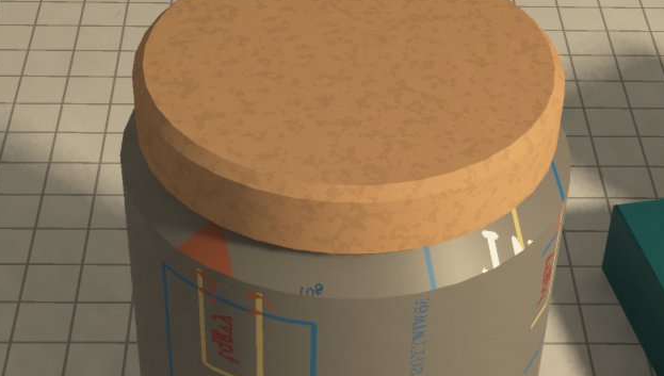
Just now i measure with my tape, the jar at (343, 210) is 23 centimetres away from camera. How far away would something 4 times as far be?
92 centimetres
